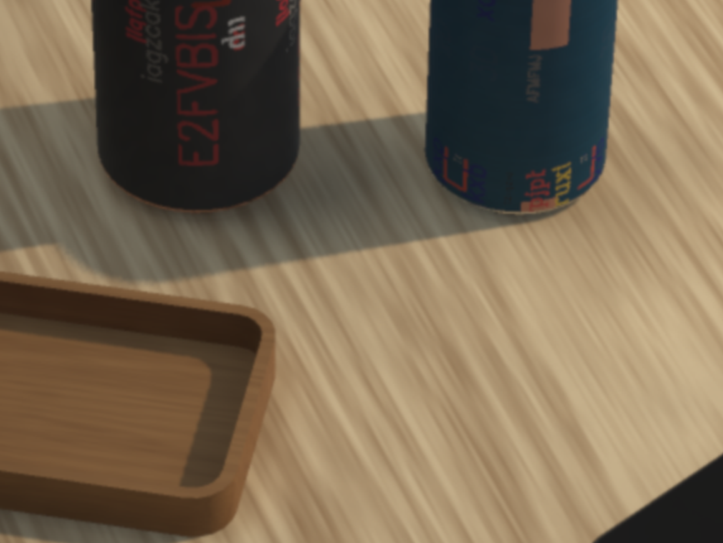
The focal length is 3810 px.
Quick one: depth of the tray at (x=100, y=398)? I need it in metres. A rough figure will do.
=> 1.3 metres.
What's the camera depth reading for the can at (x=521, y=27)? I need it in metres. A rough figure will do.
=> 1.3 metres.
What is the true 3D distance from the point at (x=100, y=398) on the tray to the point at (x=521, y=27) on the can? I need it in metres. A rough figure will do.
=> 0.2 metres.
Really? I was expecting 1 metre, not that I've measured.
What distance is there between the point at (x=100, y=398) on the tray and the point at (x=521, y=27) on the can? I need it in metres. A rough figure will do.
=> 0.2 metres.
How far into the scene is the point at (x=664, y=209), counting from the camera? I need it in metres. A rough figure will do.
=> 1.4 metres.
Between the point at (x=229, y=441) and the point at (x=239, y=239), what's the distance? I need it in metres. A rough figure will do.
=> 0.1 metres.
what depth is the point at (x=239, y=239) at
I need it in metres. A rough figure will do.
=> 1.4 metres.
